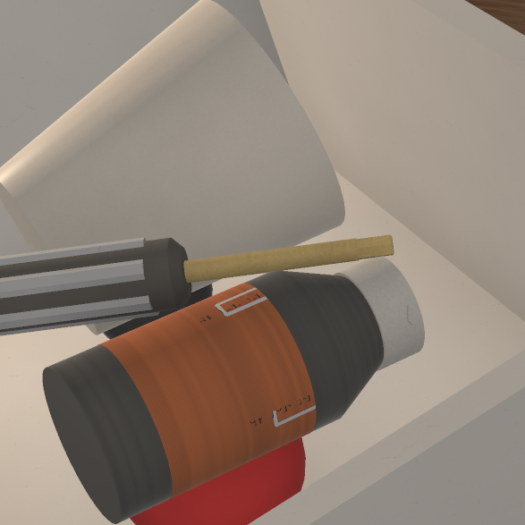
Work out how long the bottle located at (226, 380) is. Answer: That's around 10.4cm.
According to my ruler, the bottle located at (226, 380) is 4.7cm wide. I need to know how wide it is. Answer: It's 4.7cm, as stated.
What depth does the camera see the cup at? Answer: 55cm.
